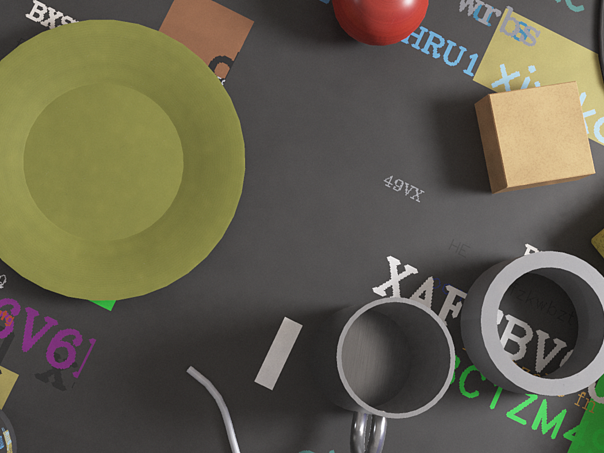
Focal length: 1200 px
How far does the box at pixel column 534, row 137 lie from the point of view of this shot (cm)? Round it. About 84 cm
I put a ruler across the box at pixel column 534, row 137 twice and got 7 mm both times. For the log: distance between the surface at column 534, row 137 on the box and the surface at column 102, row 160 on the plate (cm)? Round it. About 31 cm
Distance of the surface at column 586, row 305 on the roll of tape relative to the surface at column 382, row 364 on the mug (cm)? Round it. About 15 cm
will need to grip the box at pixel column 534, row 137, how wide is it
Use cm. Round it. About 7 cm, going by the photo. Is 7 mm a typo?
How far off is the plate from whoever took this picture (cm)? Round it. About 84 cm
